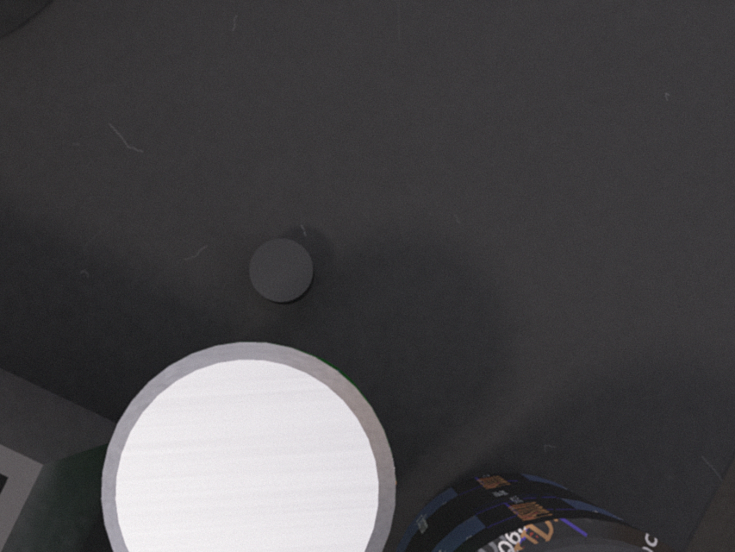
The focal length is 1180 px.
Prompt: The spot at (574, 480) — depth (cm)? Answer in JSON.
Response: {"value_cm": 38.4}

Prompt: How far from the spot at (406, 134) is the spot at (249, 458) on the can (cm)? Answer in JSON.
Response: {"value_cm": 16.1}

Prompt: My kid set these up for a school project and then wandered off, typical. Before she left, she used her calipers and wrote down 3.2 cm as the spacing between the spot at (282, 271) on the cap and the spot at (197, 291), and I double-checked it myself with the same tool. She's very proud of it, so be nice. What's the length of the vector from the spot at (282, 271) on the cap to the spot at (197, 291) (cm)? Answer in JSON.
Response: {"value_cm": 3.2}

